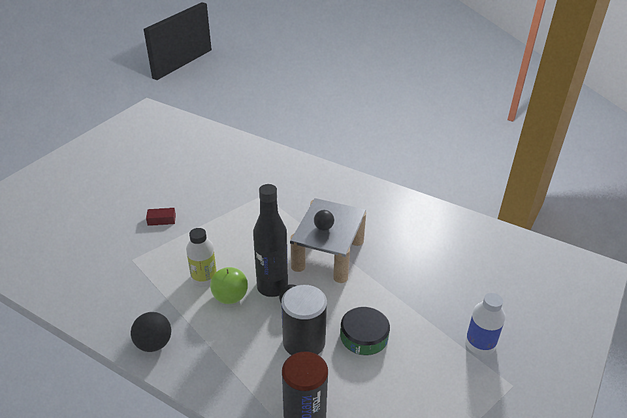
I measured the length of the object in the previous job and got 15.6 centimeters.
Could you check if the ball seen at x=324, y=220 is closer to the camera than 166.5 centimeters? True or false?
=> True.
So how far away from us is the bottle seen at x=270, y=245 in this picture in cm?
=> 101.4 centimeters.
